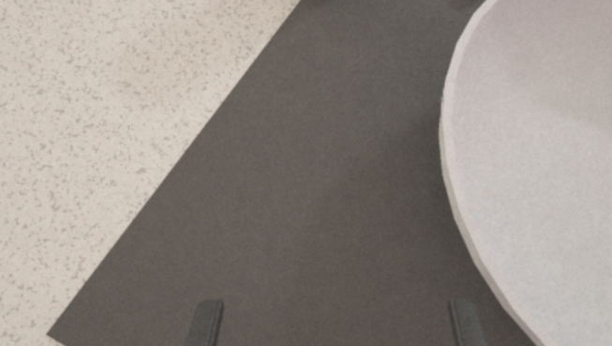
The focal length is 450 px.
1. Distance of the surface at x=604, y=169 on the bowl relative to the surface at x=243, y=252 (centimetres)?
15.7 cm
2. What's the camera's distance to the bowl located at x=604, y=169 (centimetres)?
18.7 cm
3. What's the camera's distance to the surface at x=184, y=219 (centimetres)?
16.9 cm
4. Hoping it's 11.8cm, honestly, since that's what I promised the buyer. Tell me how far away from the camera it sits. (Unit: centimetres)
16.9 cm
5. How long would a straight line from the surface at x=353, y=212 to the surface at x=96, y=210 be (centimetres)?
9.5 cm
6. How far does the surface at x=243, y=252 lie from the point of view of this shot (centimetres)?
16.6 cm
